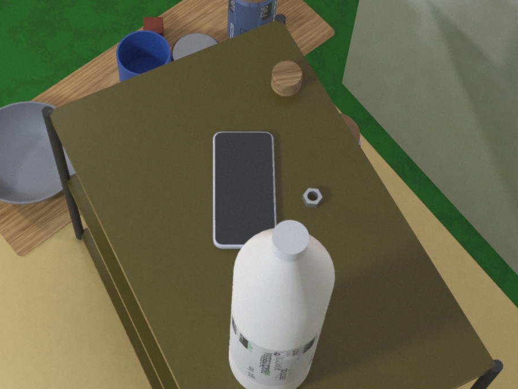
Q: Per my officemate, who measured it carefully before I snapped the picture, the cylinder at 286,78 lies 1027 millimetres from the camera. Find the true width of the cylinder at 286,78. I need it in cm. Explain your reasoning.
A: Depth = 102.7 cm (from the question)
Edge pixels: (271, 78), (301, 78)
Size in pixels = 301 - 271 = 30 px
Focal length ≈ 1060 px
Real size = depth × size in pixels / focal length = 102.7 × 30 / 1060 = 2.9 cm
